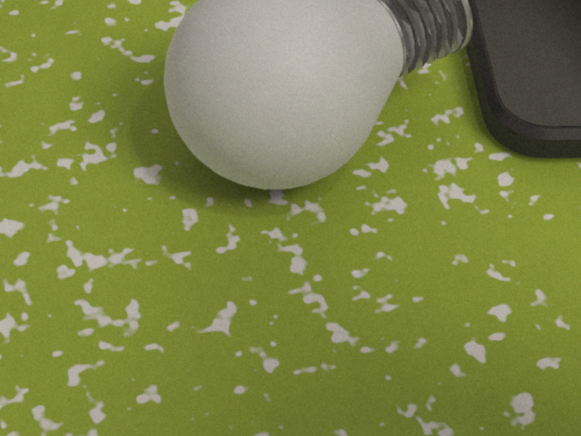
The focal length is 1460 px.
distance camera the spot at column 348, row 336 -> Approximately 24.7 centimeters
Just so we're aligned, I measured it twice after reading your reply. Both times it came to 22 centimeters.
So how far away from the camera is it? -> 22 centimeters
